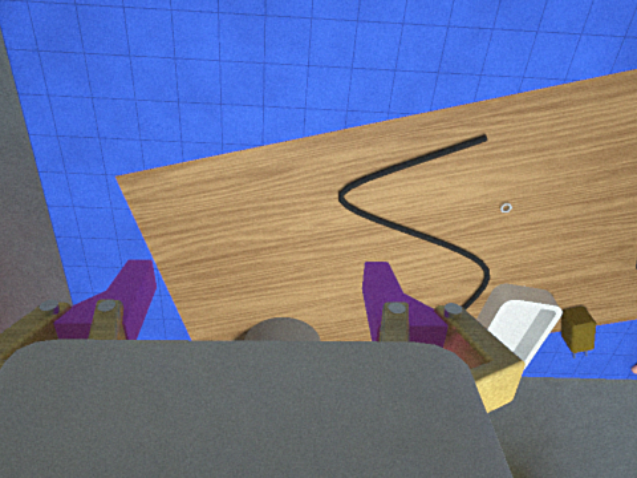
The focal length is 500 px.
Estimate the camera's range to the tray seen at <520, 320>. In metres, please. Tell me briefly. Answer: Looks like 0.56 metres.
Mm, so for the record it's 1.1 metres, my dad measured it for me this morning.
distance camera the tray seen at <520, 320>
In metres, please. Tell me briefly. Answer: I'll go with the given 1.1 metres.
